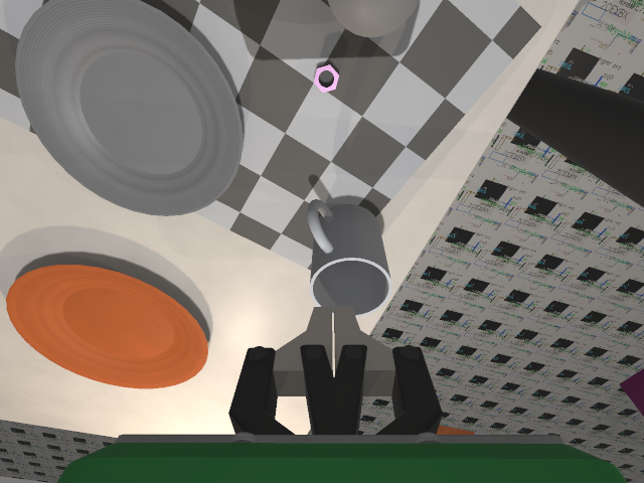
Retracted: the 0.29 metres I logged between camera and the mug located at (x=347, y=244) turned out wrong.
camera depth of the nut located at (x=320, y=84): 0.279 metres
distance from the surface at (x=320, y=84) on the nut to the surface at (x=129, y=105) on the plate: 0.174 metres
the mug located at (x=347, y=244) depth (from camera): 0.297 metres
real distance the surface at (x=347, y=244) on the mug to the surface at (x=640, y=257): 1.874 metres
